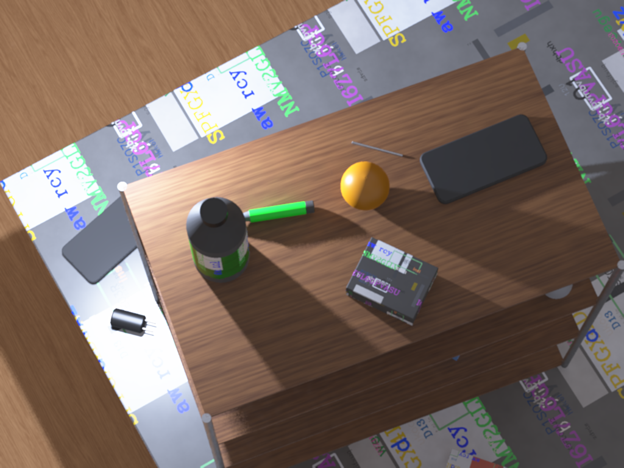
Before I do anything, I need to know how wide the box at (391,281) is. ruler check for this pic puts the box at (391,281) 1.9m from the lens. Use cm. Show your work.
Depth = 190.0 cm, as given
Opposite edges: (358, 265), (425, 296)
Size in pixels = √((425 - 358)² + (296 - 265)²) = 74 px
Focal length ≈ 1680 px
True size = depth × size in pixels / focal length = 190.0 × 74 / 1680 = 8.4 cm
